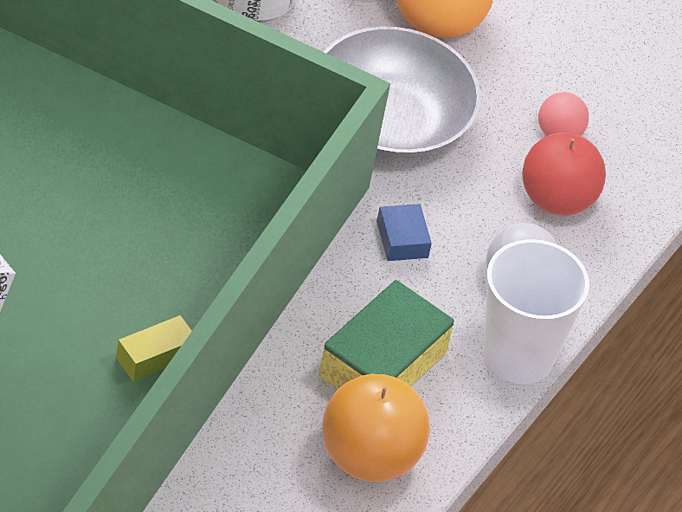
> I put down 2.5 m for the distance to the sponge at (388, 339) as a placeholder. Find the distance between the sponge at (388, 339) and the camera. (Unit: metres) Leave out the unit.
3.3
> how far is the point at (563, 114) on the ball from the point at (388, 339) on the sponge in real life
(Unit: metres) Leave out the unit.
0.3
